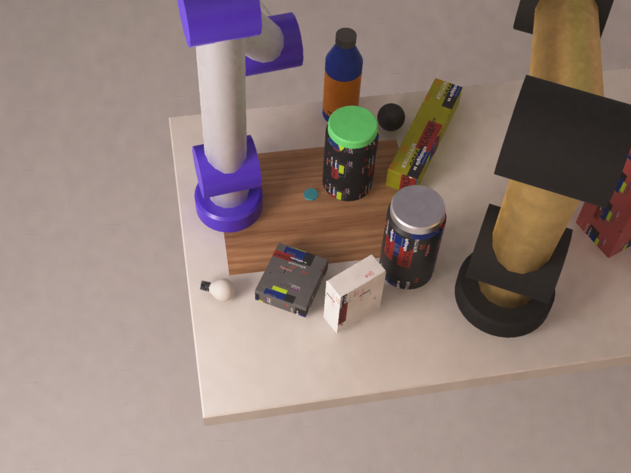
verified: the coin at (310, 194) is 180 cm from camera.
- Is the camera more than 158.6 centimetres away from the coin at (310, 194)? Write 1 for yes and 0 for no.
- 1
